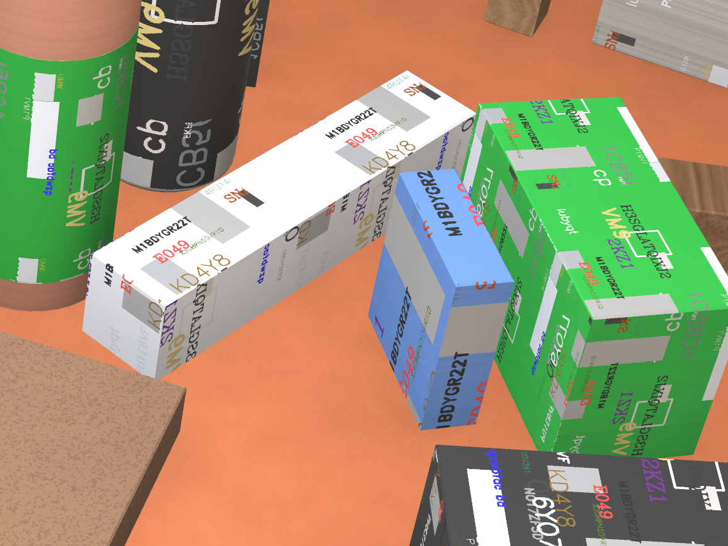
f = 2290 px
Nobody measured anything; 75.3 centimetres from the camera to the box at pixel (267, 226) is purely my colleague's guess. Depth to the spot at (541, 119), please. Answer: Close to 94.3 centimetres.
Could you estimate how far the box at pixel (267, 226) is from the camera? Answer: Roughly 92.4 centimetres.
